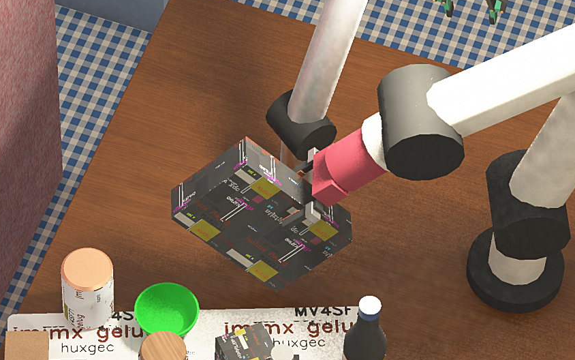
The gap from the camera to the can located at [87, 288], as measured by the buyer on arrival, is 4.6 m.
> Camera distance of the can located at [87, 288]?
4.6 m
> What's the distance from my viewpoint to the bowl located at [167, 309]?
4.73 m
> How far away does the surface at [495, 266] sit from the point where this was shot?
4.74 m
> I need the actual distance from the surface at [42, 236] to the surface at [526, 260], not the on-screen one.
1.46 m
